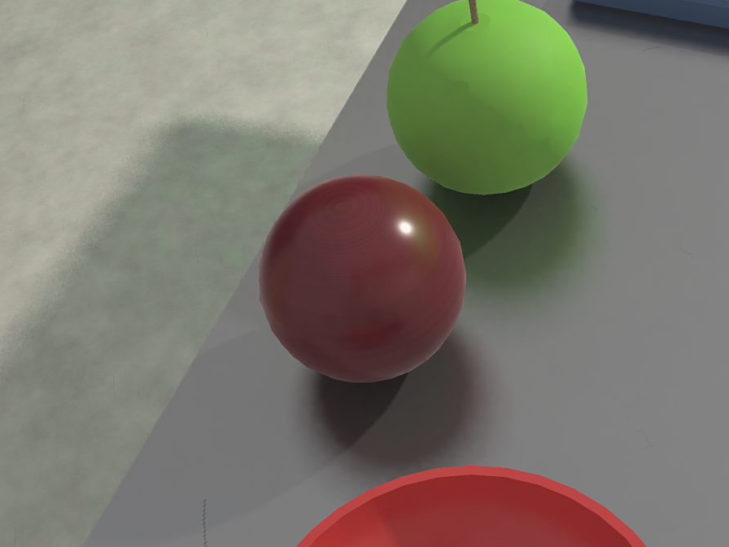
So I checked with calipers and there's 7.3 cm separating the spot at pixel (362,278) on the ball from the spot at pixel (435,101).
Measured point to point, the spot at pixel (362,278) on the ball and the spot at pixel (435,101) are 7.3 cm apart.
